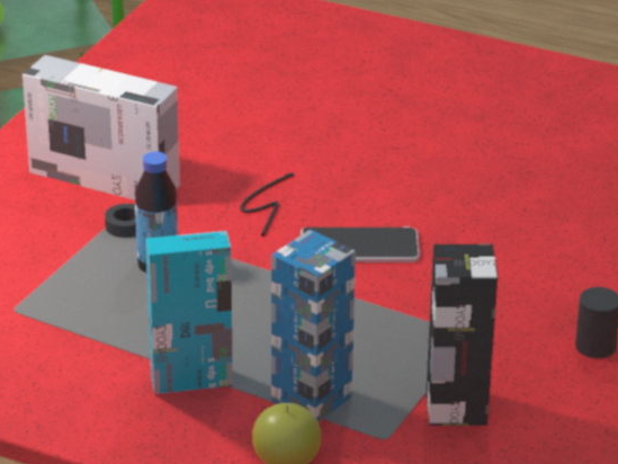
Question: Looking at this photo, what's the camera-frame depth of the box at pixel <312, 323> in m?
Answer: 2.46 m

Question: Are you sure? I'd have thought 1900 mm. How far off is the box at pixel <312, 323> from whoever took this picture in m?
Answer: 2.46 m

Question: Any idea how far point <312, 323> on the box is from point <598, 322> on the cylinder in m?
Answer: 0.38 m

